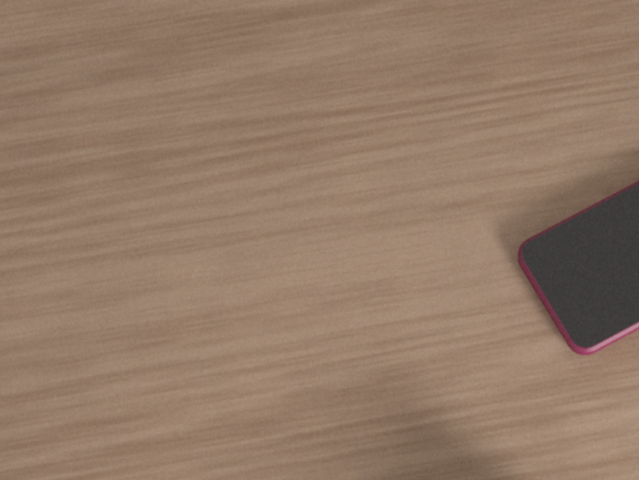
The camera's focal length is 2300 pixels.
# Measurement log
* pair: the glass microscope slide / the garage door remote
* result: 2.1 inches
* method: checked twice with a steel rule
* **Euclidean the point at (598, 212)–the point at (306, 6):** 8 inches
